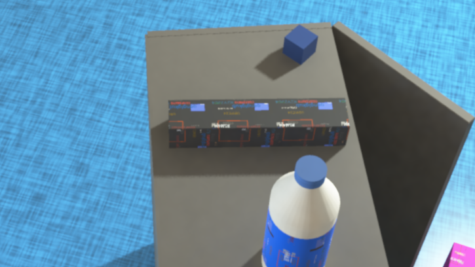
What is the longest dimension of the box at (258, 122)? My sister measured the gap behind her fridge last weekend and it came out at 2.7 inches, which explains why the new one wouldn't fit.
approx. 8.3 inches

